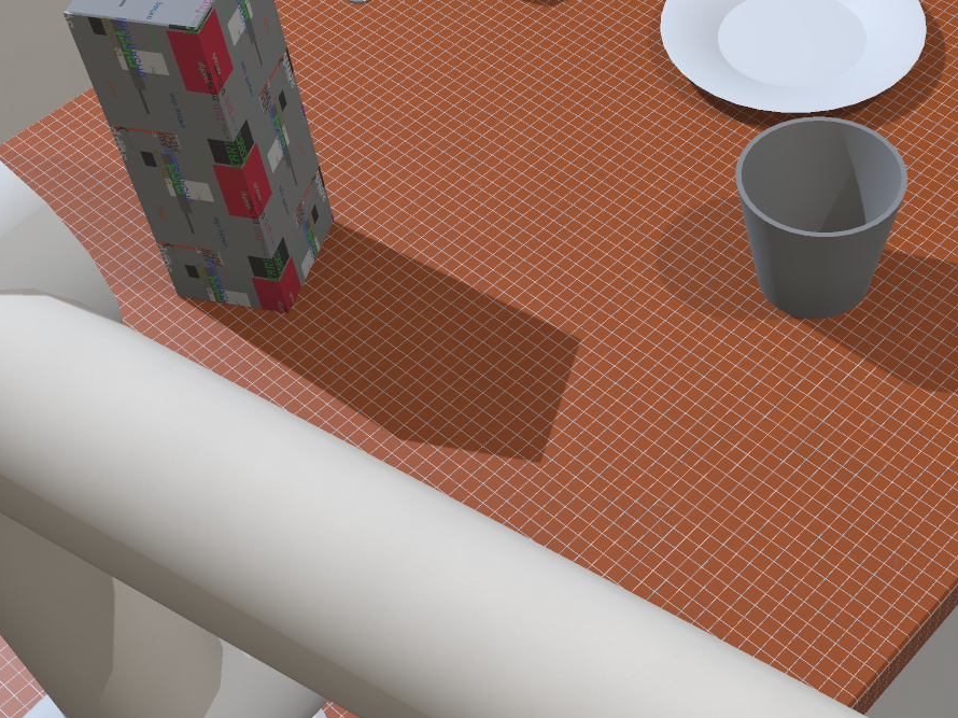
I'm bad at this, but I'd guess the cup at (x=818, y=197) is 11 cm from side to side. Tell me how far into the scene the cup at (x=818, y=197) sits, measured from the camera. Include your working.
Actual size: about 8.4 cm
Endpoints: (737, 185), (885, 242)
Size in the image = sqrt((885 - 737)^2 + (242 - 185)^2) = 159 px
Focal length: about 1560 px
Distance = focal length * actual size / size in the image = 1560 * 8.4 / 159 = 82.4 cm
